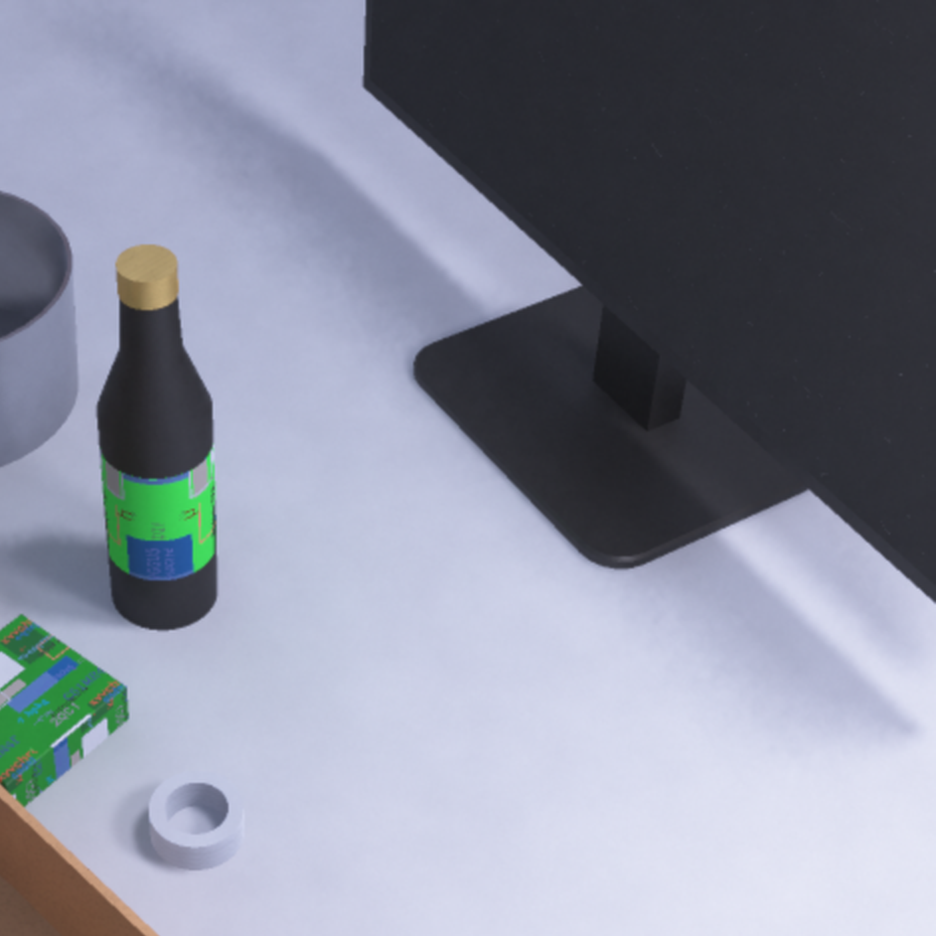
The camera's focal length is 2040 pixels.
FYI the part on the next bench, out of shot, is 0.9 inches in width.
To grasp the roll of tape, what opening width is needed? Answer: 1.8 inches
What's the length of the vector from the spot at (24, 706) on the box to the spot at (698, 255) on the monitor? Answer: 17 inches
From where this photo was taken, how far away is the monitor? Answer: 43.4 inches
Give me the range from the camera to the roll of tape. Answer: 40.6 inches
